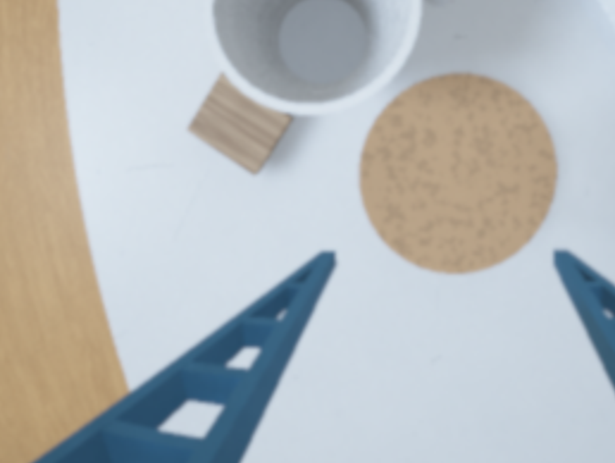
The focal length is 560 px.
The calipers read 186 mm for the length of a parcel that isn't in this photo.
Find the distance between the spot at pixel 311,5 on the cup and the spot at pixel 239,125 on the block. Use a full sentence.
The 3D distance between the spot at pixel 311,5 on the cup and the spot at pixel 239,125 on the block comes to 64 mm.
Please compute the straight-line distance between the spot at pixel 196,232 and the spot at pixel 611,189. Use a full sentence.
Going straight from the spot at pixel 196,232 to the spot at pixel 611,189 covers 211 mm.
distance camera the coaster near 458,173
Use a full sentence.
The camera is separated from the coaster near 458,173 by 254 mm.
